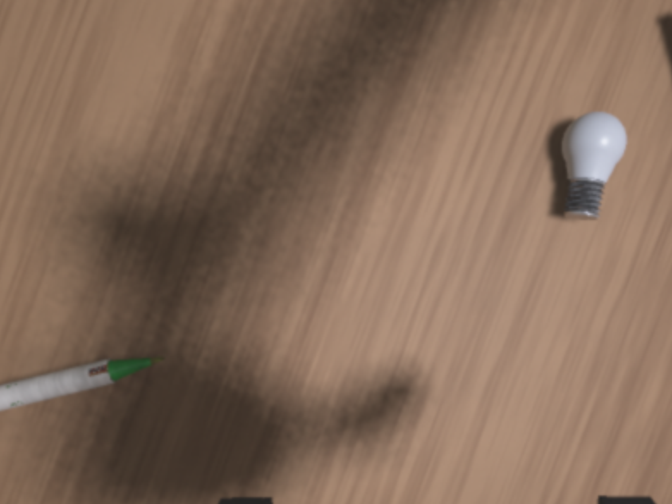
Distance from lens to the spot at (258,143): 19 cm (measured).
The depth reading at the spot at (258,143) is 19 cm.
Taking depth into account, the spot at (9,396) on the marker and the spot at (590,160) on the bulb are 20.3 cm apart.
